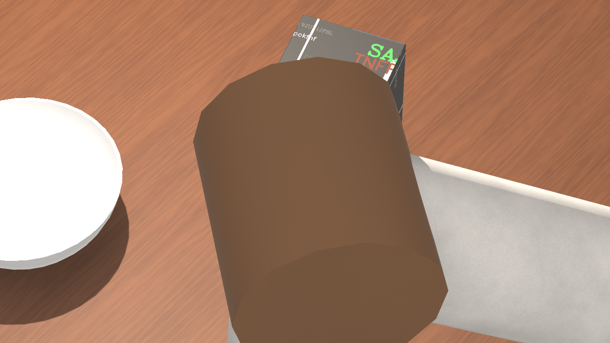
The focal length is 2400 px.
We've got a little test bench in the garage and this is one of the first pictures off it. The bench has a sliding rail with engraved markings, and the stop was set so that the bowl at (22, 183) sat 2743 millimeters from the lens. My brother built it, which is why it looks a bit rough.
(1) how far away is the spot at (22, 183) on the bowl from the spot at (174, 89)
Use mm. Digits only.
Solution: 222
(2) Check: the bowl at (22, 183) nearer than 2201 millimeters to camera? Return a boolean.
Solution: False
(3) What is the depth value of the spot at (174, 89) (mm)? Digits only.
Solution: 2834
